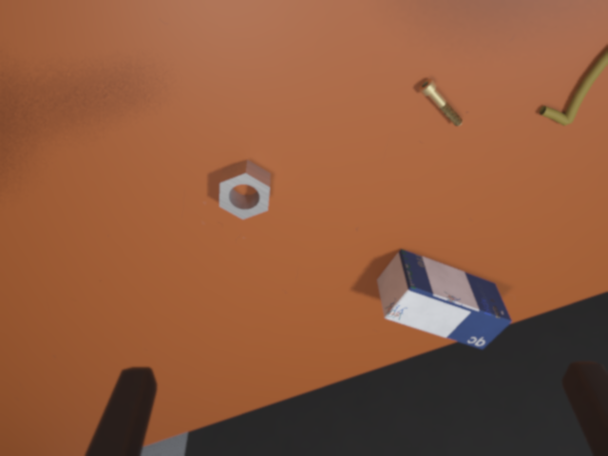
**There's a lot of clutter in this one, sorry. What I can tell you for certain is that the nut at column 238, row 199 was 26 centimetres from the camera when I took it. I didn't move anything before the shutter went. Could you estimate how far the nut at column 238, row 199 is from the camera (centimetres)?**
26 centimetres.

